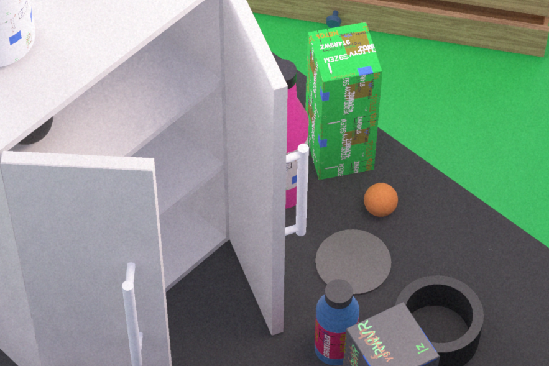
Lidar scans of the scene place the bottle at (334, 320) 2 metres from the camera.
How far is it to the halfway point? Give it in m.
1 metre
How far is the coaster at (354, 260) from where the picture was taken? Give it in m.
about 2.15 metres
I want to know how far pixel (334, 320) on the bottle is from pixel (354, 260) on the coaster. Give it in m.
about 0.16 metres
